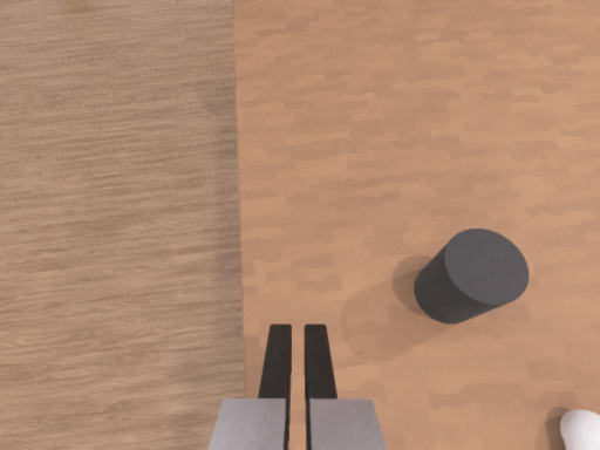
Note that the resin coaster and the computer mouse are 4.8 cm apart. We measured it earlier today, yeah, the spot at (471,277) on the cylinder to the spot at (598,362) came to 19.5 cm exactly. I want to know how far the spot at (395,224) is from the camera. Depth: 40.9 cm.
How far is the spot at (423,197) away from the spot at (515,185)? It comes to 12.6 cm.
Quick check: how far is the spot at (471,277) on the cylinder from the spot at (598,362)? I get 19.5 cm.
